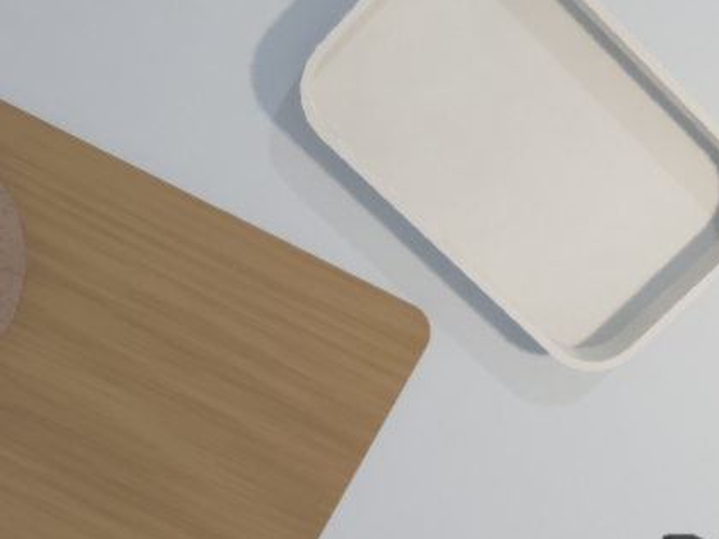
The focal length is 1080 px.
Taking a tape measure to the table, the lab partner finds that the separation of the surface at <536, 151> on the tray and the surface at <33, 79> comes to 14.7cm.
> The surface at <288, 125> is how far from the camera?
Roughly 31.4cm.
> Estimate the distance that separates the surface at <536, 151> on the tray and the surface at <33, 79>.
14.7cm.
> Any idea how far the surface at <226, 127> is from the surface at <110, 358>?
Roughly 8cm.
